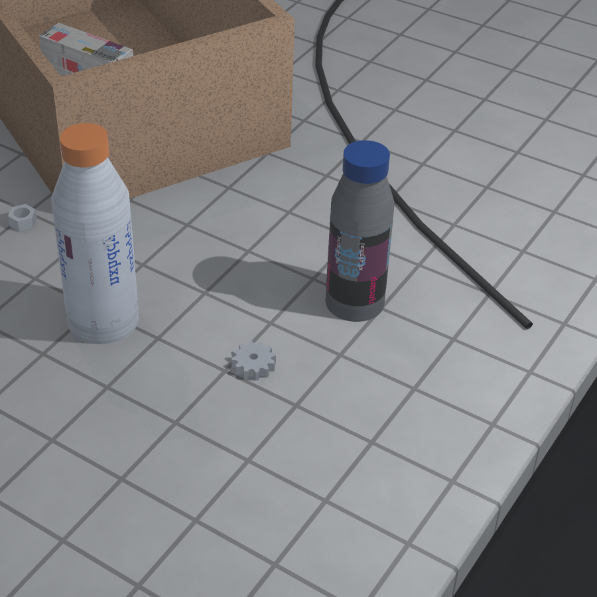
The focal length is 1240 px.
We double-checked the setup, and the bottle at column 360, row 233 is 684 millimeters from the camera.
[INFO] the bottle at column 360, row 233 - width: 34 millimeters
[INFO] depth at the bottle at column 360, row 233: 684 millimeters
